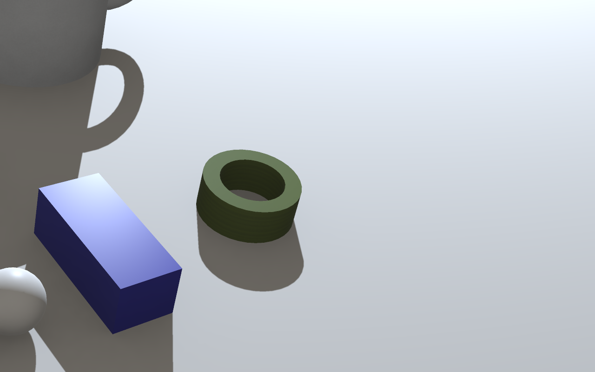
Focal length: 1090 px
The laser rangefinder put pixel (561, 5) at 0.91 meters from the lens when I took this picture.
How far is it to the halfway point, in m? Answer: 0.455 meters
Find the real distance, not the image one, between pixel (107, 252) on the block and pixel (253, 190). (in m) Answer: roughly 0.128 meters
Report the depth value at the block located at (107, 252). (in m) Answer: roughly 0.502 meters
